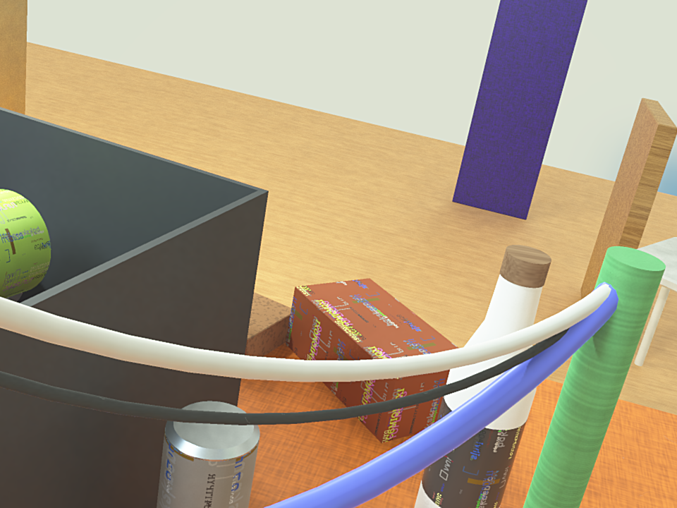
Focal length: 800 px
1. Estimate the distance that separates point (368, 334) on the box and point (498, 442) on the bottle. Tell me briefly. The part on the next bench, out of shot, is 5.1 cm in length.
About 21.4 cm, straight-line.
